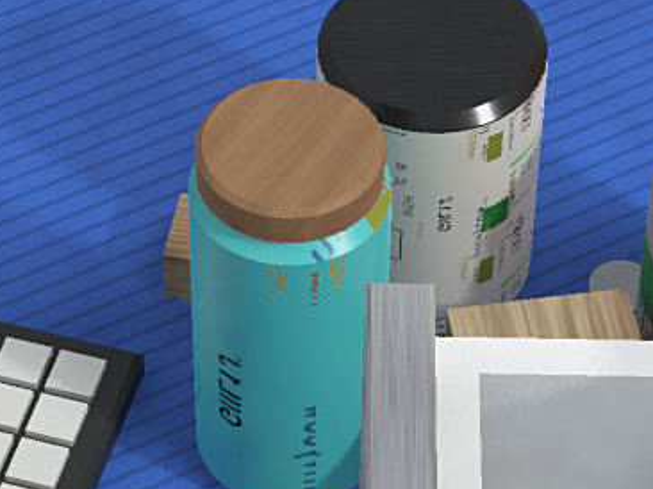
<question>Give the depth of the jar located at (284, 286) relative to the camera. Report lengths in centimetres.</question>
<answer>93.1 centimeters</answer>
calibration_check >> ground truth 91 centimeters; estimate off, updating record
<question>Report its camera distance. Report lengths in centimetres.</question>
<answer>91 centimeters</answer>
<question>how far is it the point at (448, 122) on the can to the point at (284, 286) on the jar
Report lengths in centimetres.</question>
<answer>8.8 centimeters</answer>
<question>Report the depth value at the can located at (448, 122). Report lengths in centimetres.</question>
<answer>96.4 centimeters</answer>
